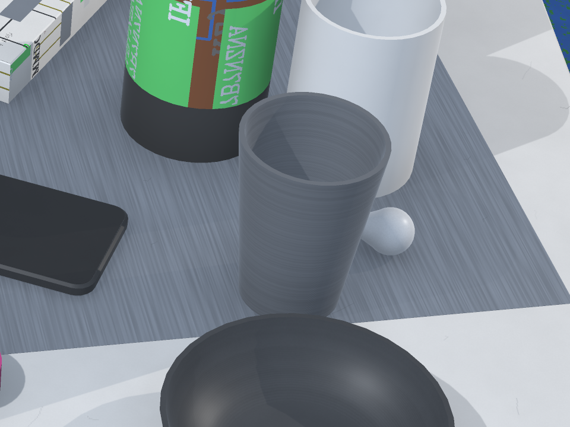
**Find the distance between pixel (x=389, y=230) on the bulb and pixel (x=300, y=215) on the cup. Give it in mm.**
111 millimeters.

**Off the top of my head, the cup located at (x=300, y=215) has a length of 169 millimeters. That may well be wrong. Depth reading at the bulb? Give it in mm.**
1136 millimeters.

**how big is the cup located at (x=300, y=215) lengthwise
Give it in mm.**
121 millimeters.

